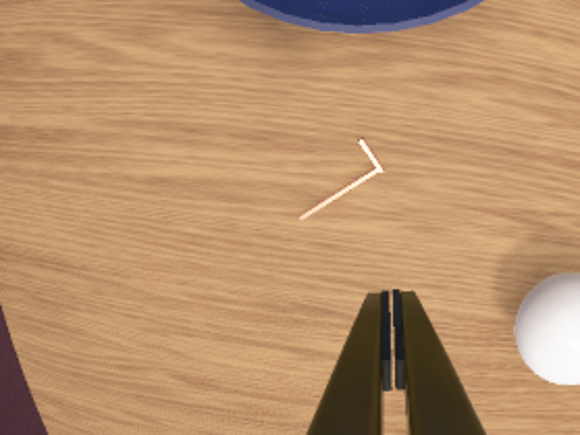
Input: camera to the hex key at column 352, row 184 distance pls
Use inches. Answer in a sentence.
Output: The range from the camera to the hex key at column 352, row 184 is 9 inches.
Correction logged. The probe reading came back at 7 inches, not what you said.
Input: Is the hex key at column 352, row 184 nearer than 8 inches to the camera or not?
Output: Yep.
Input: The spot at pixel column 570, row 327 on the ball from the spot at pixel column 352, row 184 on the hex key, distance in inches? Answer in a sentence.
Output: The vector from the spot at pixel column 570, row 327 on the ball to the spot at pixel column 352, row 184 on the hex key has a length of 4 inches.
